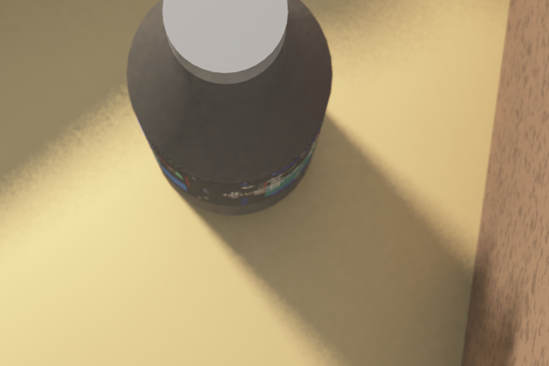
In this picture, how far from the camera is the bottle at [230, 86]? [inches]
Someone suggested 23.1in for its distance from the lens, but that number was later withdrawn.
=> approximately 17.8in
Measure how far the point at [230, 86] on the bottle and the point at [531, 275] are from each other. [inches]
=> approximately 4.6in
